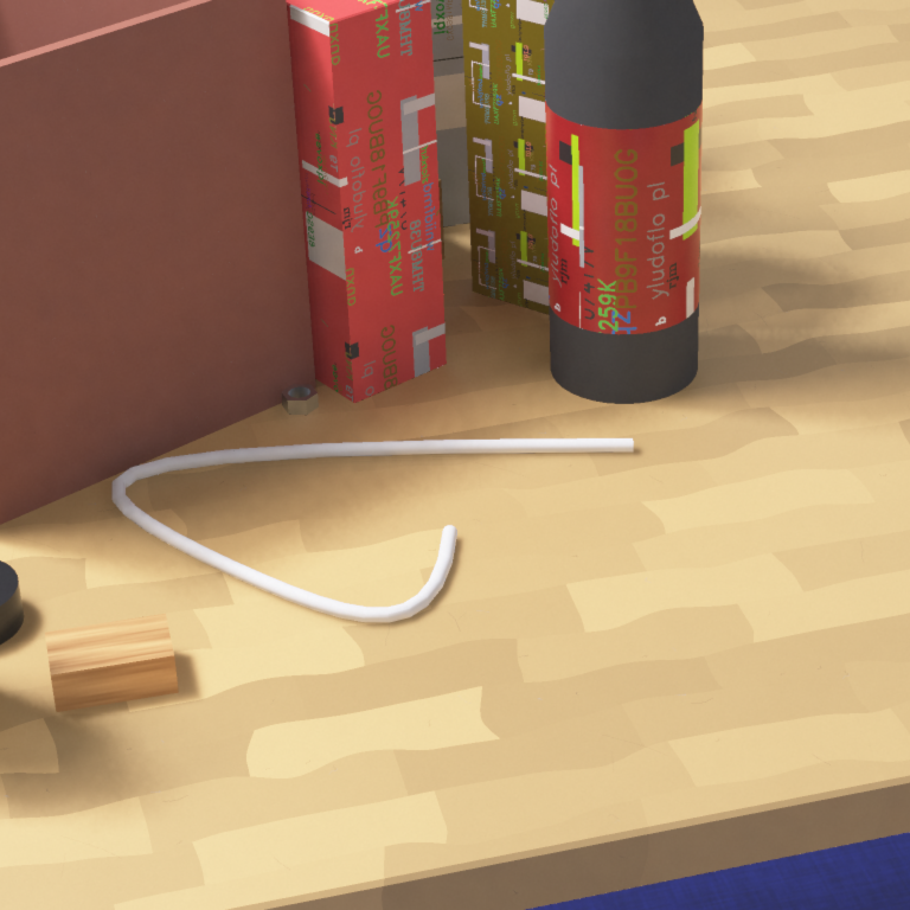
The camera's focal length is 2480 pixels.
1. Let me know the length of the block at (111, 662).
51 millimetres.
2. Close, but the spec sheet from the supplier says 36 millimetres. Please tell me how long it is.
36 millimetres.
